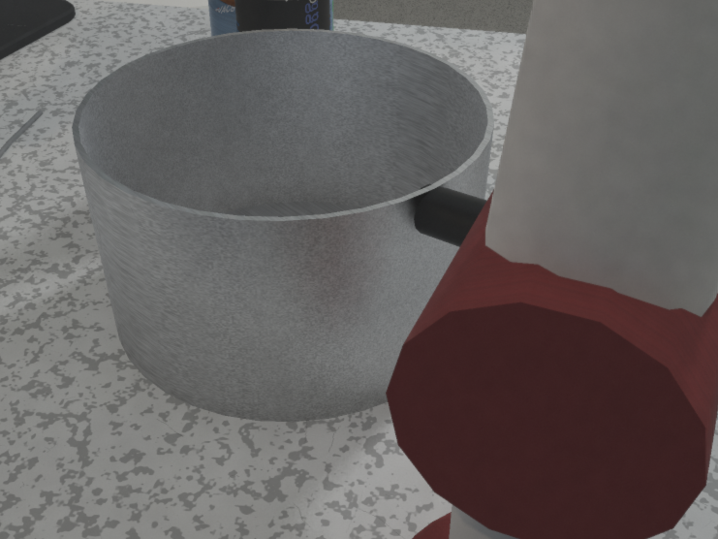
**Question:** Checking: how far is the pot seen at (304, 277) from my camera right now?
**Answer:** It's roughly 40.2 centimeters from the lens.

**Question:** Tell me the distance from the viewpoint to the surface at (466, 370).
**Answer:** Estimated at 22.3 centimeters.

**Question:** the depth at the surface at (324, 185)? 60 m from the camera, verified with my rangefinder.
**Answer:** It looks closer to 59.8 centimeters, so I'd double-check that 60 m.

